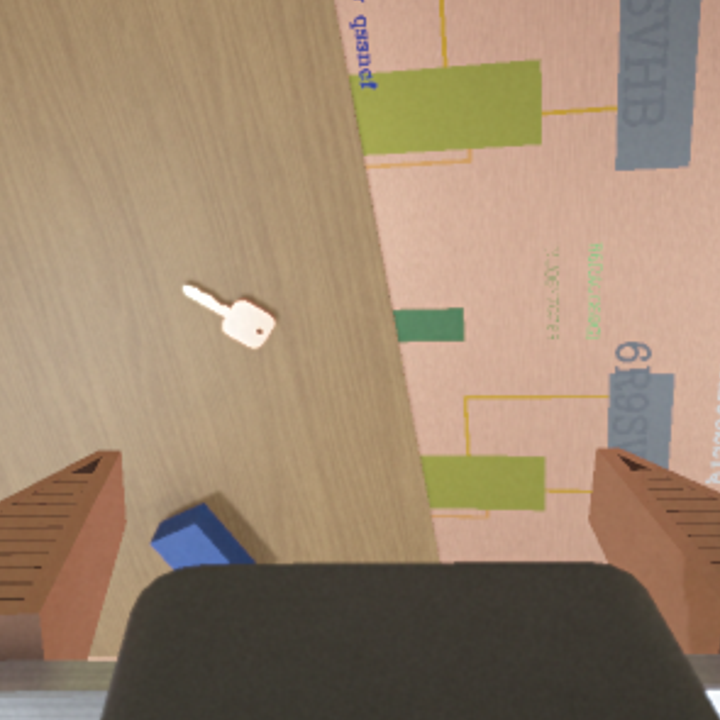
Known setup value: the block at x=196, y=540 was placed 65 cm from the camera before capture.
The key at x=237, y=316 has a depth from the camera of 56 cm.
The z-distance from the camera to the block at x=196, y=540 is 65 cm.
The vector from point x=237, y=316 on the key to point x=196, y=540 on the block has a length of 19 cm.
